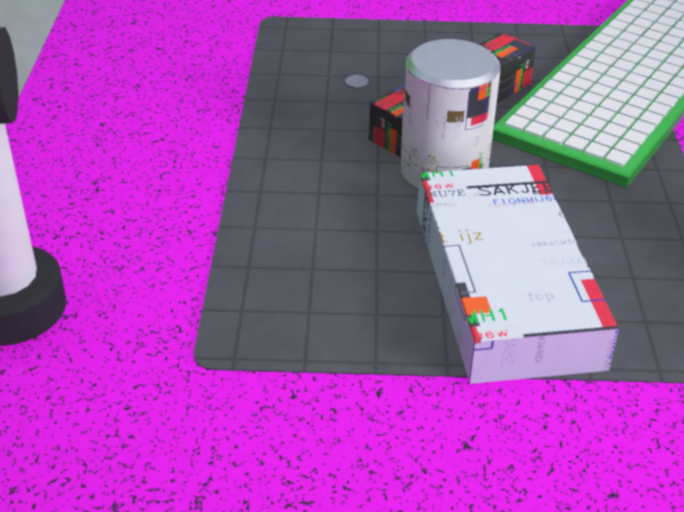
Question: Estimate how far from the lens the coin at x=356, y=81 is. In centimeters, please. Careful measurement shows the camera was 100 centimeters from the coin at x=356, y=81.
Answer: 100 centimeters.

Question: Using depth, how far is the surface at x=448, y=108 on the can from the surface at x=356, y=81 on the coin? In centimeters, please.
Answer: 21.4 centimeters.

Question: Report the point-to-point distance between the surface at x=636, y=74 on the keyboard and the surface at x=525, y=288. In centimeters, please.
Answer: 37.2 centimeters.

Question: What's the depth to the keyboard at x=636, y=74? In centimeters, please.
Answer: 99.1 centimeters.

